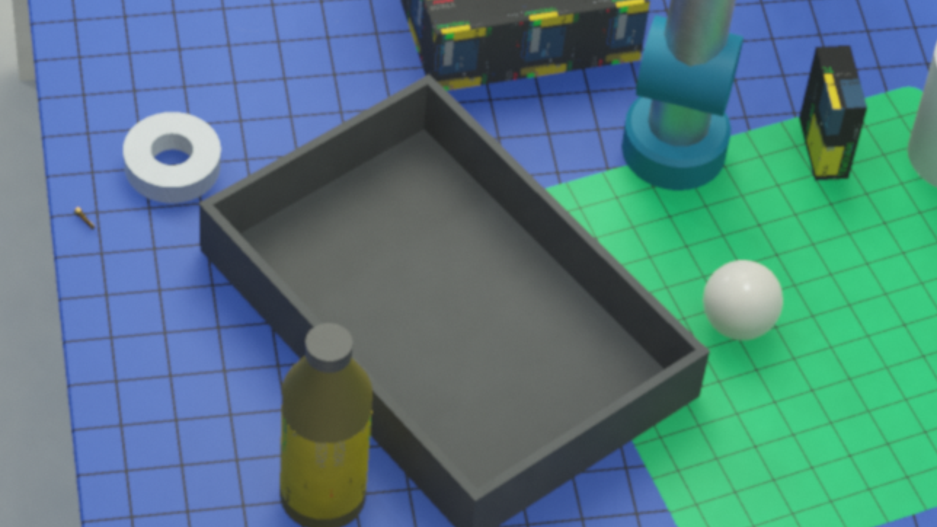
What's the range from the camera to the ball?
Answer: 2.05 meters
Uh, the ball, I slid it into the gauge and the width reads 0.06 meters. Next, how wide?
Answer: 0.06 meters
